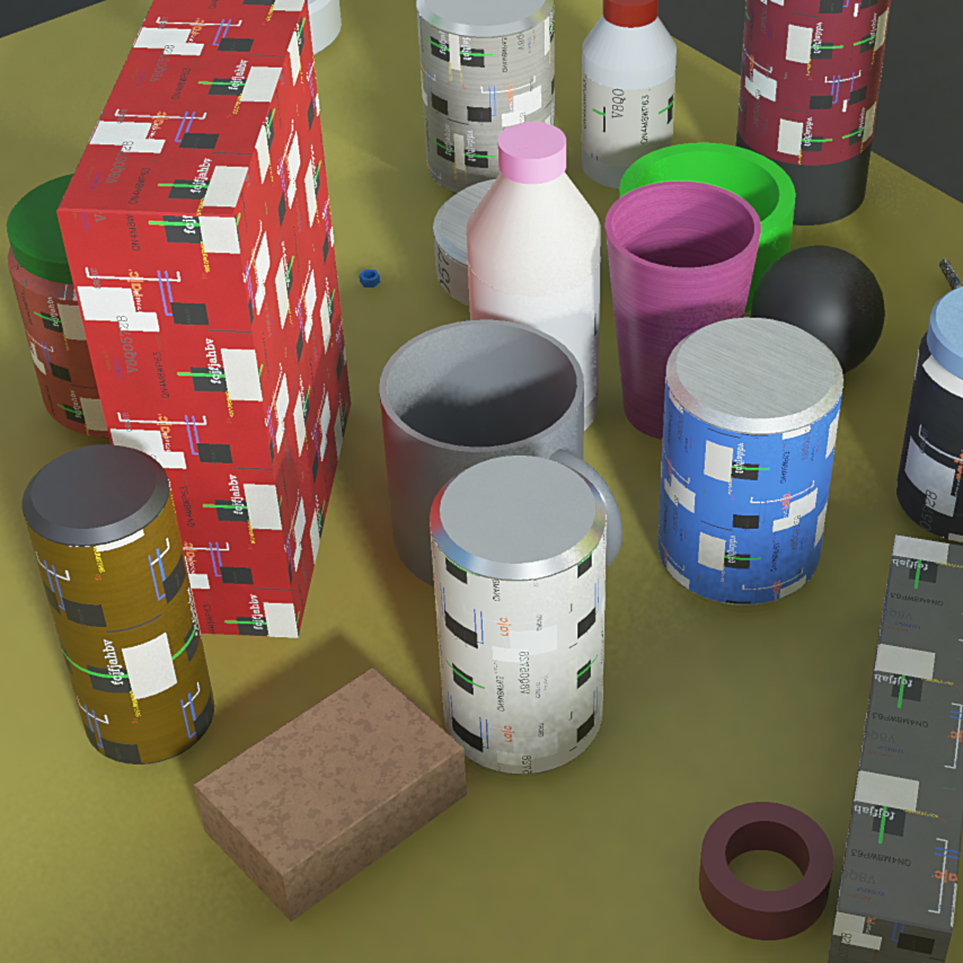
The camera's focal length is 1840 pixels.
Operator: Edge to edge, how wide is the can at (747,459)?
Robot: 7.1 cm.
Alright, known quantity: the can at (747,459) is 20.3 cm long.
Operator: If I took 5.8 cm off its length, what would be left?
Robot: 14.5 cm.
